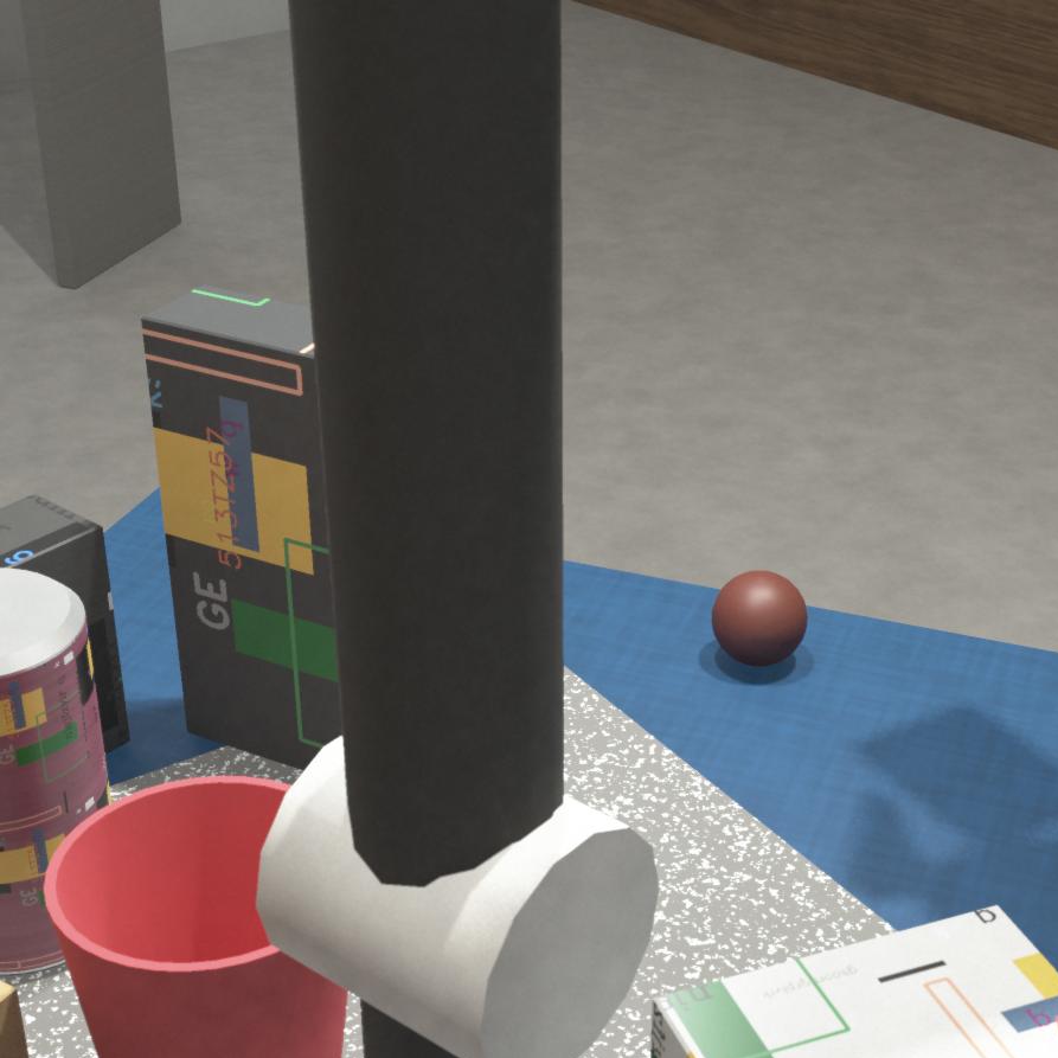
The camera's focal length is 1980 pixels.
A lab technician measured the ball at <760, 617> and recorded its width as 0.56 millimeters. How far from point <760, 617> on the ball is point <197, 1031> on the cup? I get 347 millimeters.
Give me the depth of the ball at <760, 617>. It's 803 millimeters away.
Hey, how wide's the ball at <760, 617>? It looks closer to 39 millimeters, so I'd double-check that 0.56 millimeters.
